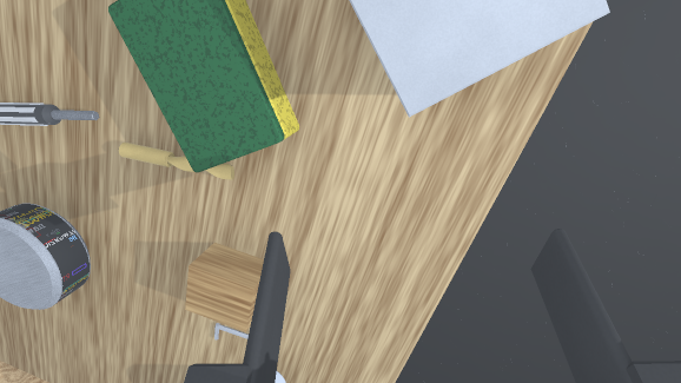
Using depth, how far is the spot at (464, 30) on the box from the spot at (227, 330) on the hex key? About 28.8 centimeters.
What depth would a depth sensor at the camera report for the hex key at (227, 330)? About 31.5 centimeters.
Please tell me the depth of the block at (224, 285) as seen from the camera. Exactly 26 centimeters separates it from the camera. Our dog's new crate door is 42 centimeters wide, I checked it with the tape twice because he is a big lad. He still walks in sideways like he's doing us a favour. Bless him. 26 centimeters.
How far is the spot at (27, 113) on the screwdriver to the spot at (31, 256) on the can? About 10.8 centimeters.
